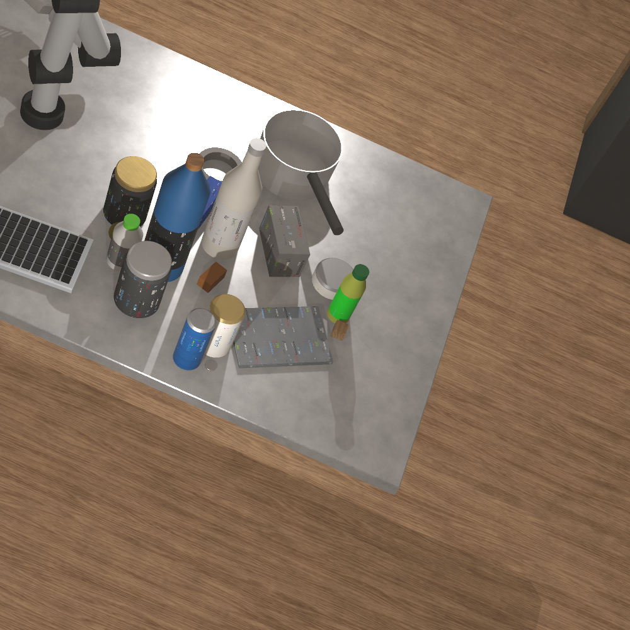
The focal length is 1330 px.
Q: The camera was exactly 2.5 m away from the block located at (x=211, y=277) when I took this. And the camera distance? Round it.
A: 2.5 m
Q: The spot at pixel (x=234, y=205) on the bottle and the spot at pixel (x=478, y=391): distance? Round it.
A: approx. 1.2 m
